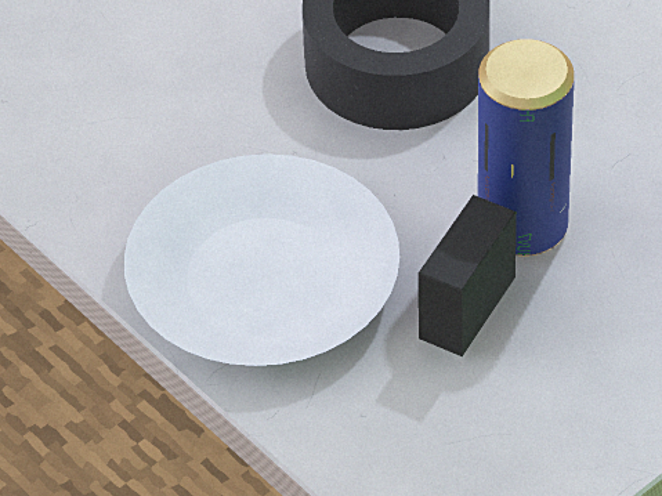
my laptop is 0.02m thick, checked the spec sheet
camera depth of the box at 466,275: 1.69m
